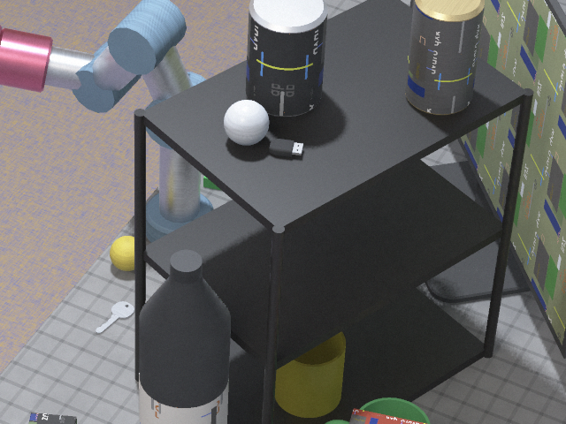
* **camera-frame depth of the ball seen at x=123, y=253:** 8.1 feet
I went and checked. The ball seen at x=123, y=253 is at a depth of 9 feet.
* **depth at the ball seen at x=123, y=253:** 9 feet
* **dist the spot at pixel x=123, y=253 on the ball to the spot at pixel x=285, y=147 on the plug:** 1.6 feet
